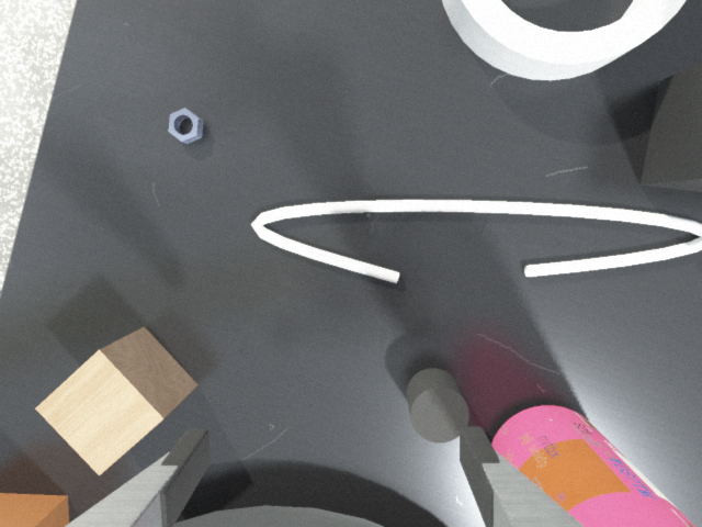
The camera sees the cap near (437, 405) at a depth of 202mm.
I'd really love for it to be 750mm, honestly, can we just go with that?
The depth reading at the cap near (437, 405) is 202mm.
